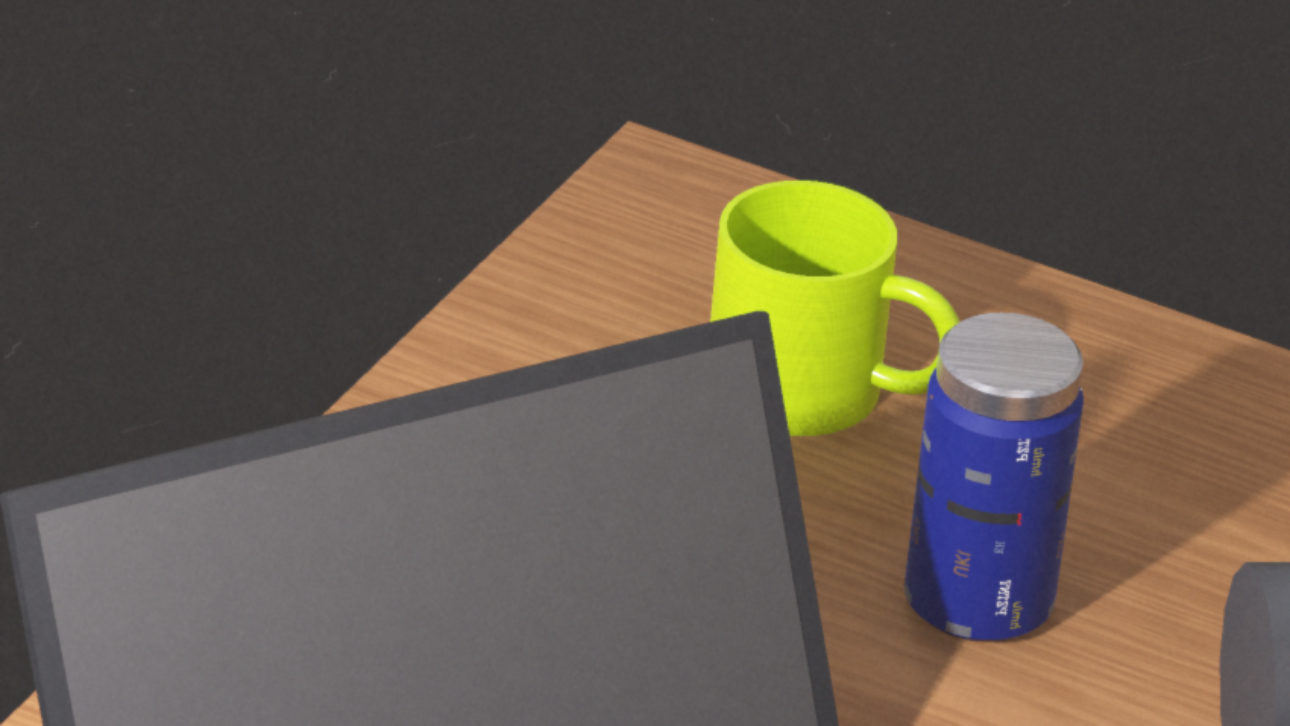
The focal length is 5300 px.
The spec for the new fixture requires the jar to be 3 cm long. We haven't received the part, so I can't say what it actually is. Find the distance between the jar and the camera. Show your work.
Actual size ~ 13.3 cm
Opposite edges: (971, 640), (1016, 315)
Size in the image = sqrt((1016 - 971)**2 + (640 - 315)**2) = 328 px
Depth = focal length * actual size / size in the image = 5300 * 13.3 / 328 = 214.9 cm
